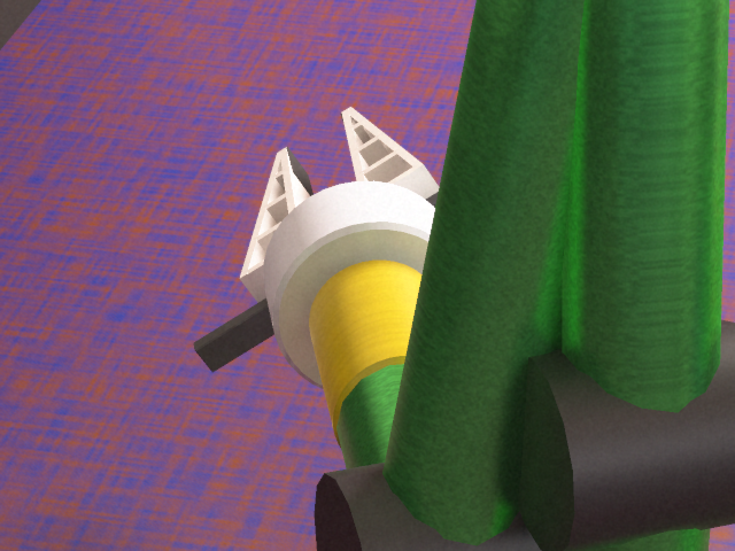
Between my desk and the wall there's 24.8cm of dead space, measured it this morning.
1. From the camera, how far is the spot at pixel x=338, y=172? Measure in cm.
Seen from the camera, the spot at pixel x=338, y=172 lies at a depth of 118.8cm.
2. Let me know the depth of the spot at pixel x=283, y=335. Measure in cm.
The spot at pixel x=283, y=335 sits 83.8cm from the camera.
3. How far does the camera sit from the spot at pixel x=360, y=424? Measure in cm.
The depth of the spot at pixel x=360, y=424 is 75.5cm.
